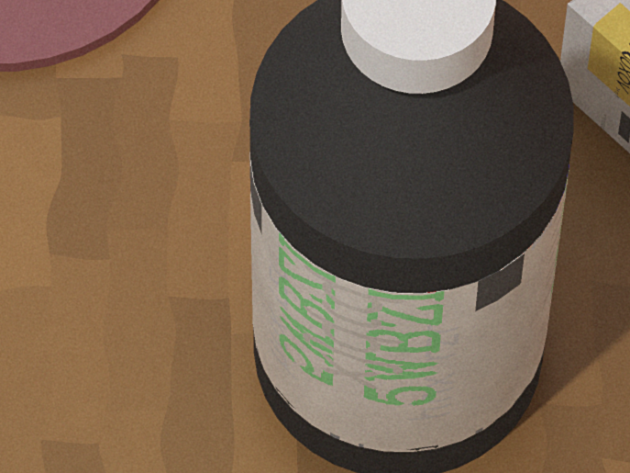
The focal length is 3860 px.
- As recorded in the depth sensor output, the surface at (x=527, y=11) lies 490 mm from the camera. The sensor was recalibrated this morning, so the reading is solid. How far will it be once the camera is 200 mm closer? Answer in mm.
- 290 mm
